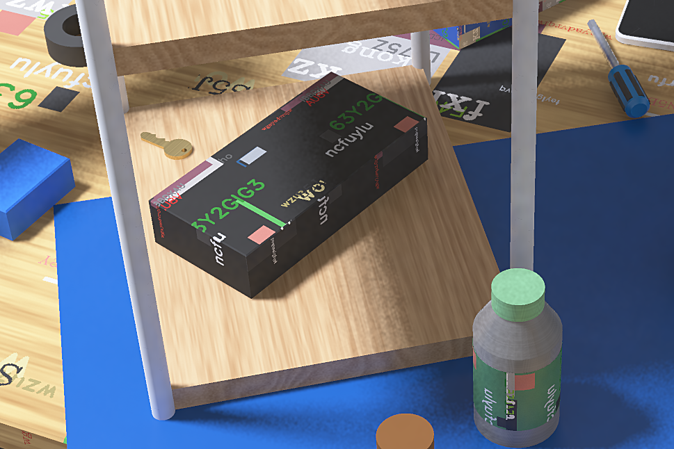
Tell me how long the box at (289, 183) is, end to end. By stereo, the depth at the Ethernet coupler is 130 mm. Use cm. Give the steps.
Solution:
Depth: about 114.4 cm
Edges: (186, 260), (389, 100)
Size in pixels = sqrt((389 - 186)^2 + (260 - 100)^2) = 258 px
Focal length: about 1720 px
Actual size = depth * size in pixels / focal length = 114.4 * 258 / 1720 = 17.2 cm
